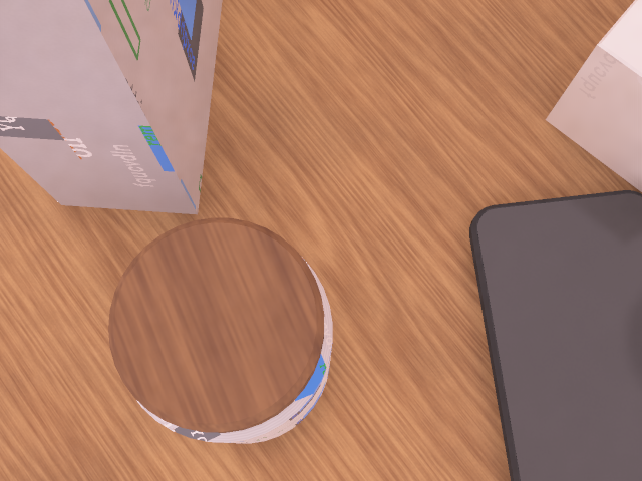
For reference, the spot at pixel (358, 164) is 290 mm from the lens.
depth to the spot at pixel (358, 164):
290 mm
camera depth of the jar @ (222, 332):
189 mm
